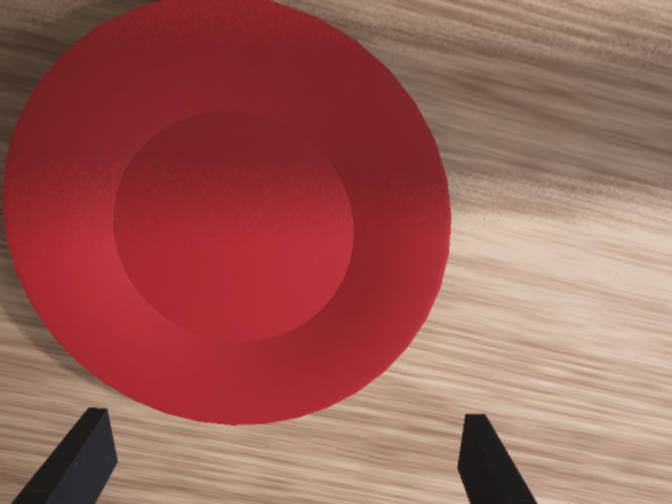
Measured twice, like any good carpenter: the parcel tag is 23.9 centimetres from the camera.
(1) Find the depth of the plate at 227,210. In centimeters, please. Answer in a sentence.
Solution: The plate at 227,210 is at a depth of 23.7 cm.
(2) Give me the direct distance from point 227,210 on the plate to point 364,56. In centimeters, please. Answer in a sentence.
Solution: The segment joining point 227,210 on the plate and point 364,56 has a length of 10.4 cm.
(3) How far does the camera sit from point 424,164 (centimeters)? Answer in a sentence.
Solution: The scene depth at point 424,164 is 22.3 cm.
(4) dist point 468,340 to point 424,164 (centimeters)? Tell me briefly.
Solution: Straight-line distance, point 468,340 to point 424,164: 11.8 cm.
